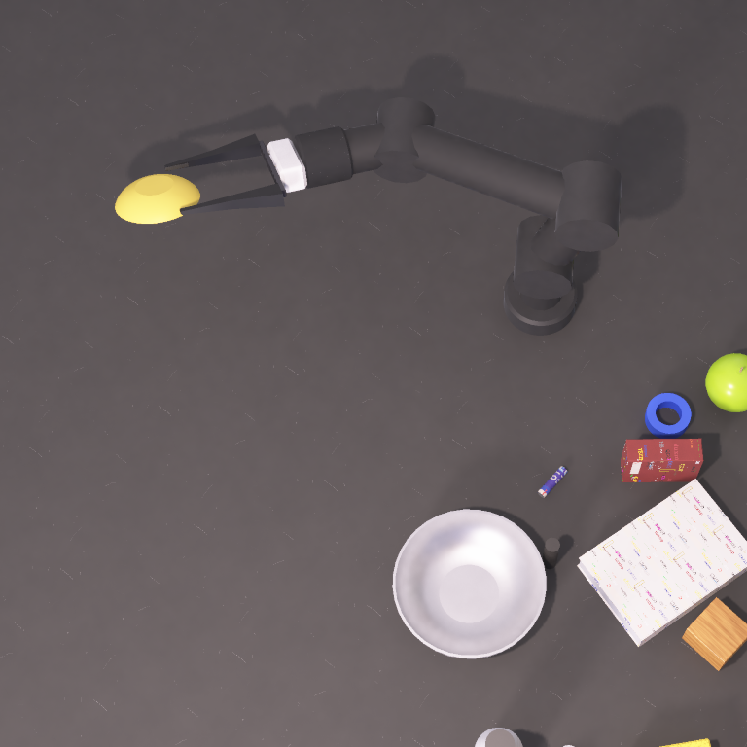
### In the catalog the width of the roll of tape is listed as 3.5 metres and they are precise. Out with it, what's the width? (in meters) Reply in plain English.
It looks closer to 0.05 metres, so I'd double-check that 3.5 metres.

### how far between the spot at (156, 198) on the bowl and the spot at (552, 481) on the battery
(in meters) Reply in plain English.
I'd say 0.57 metres.

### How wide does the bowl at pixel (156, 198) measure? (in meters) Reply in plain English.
Just about 0.09 metres.

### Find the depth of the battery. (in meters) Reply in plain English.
I'd estimate 1.74 metres.

